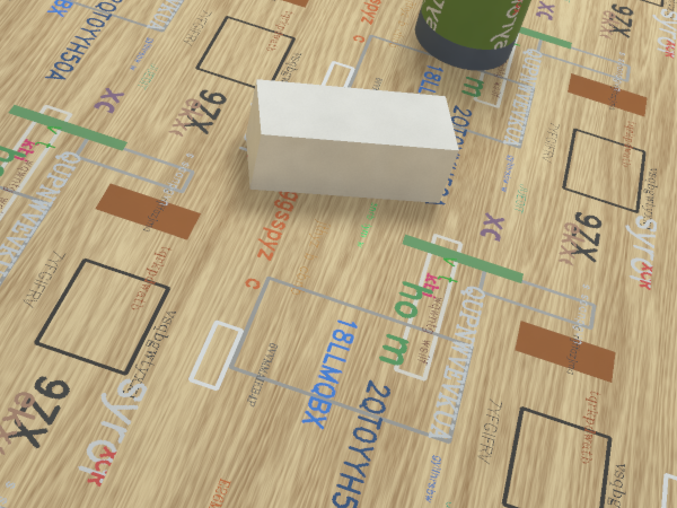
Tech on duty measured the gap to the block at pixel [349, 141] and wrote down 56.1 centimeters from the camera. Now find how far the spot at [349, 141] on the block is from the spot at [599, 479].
19 centimeters.
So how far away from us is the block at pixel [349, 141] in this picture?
56.1 centimeters.
